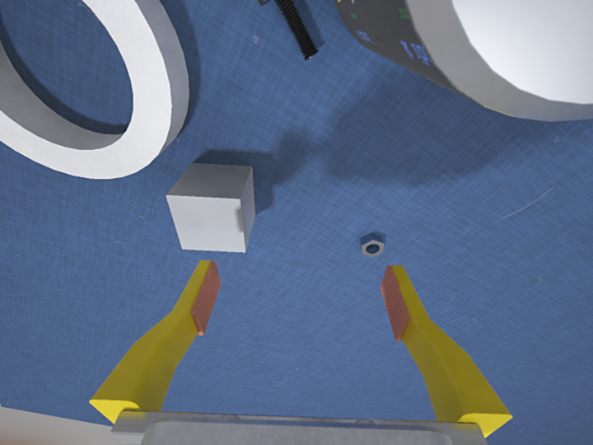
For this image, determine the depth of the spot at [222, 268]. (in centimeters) 23.2 cm
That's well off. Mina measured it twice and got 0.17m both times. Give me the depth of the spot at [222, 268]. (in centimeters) 17 cm
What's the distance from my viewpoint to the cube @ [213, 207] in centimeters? 10.5 cm
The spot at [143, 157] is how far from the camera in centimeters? 10.5 cm
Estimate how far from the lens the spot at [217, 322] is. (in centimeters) 20.9 cm
